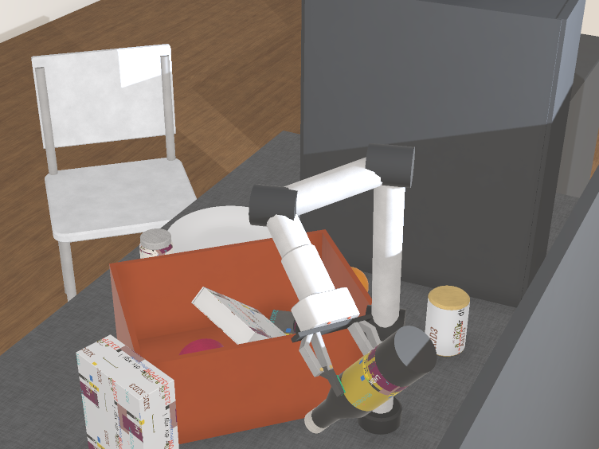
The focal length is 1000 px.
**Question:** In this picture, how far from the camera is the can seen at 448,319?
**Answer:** 175.9cm

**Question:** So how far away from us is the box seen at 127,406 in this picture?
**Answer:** 143.2cm

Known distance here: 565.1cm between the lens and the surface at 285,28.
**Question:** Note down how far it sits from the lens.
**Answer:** 565.1cm

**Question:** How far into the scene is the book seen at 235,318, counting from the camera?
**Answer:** 158.8cm

